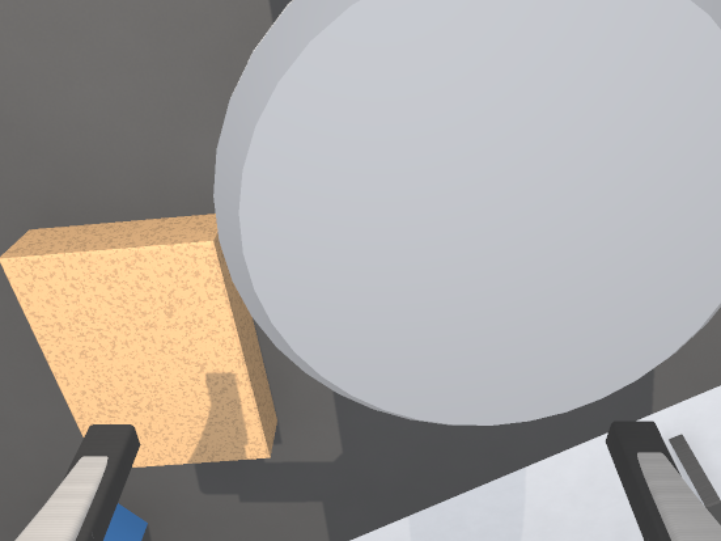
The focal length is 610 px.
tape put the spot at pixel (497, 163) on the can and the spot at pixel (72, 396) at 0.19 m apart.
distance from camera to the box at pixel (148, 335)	0.198 m
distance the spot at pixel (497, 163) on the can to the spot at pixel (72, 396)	0.19 m
